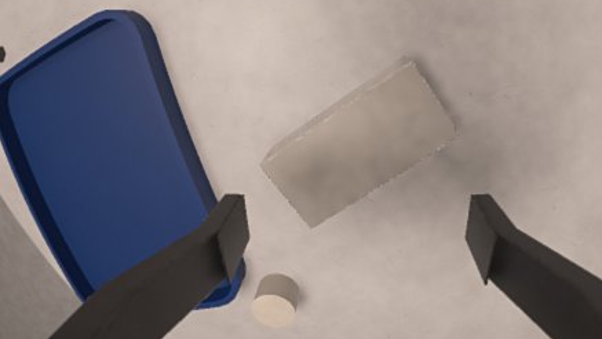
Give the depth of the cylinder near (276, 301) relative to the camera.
30.9 centimetres.

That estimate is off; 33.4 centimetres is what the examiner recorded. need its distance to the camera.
33.4 centimetres.

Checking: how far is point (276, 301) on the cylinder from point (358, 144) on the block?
16.6 centimetres.

